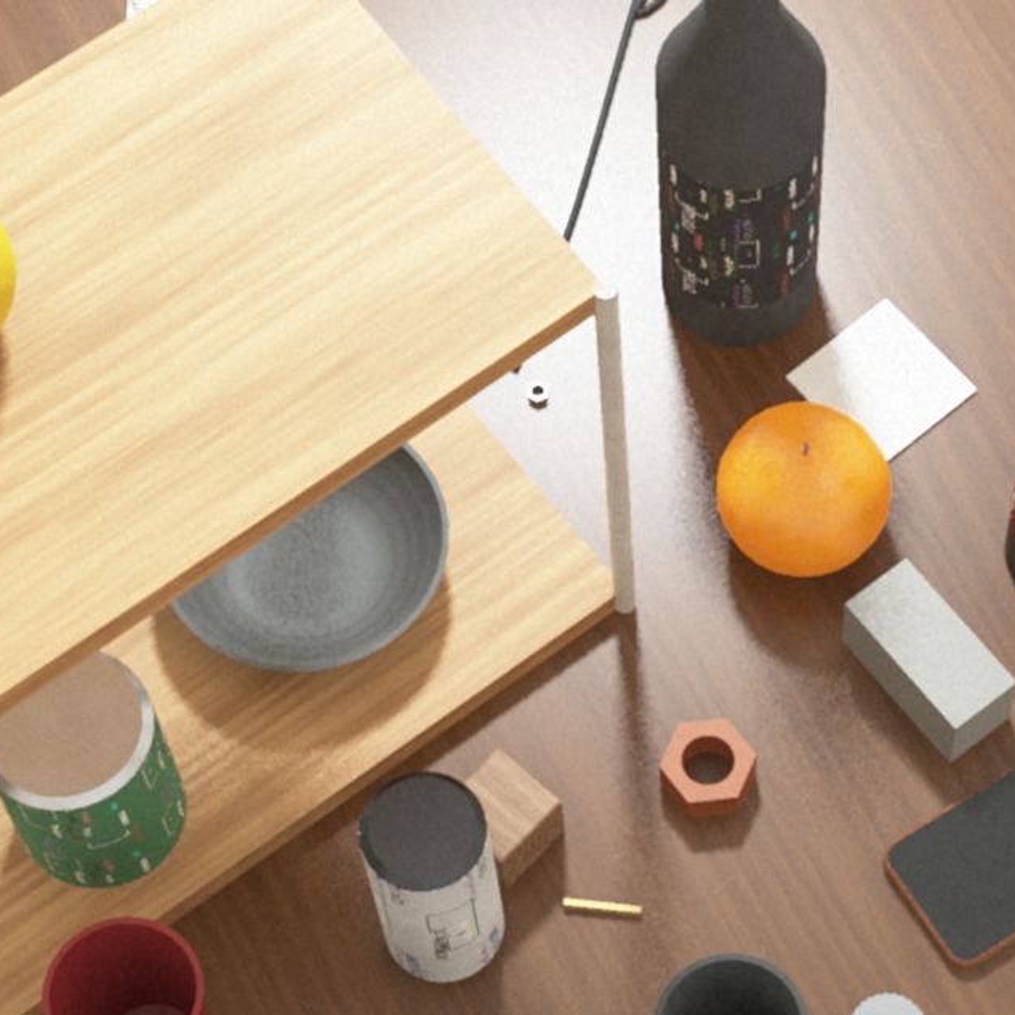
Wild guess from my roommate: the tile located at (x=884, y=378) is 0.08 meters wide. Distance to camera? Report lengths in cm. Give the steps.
True size: about 6.5 cm
Edges: (835, 337), (926, 429)
Size in pixels = sqrt((926 - 835)^2 + (429 - 337)^2) = 129 px
Focal length: about 3560 px
Depth = focal length * true size / size in pixels = 3560 * 6.5 / 129 = 179.4 cm
